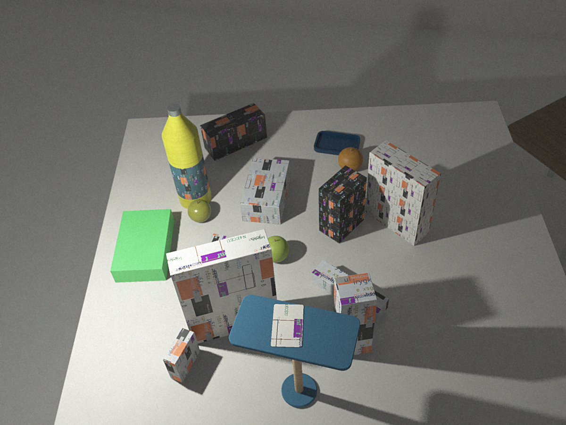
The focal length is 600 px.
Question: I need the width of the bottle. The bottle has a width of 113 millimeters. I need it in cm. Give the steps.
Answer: Actual span ≈ 11.3 cm (your figure)
No estimate is needed, so the answer is 11.3 cm.
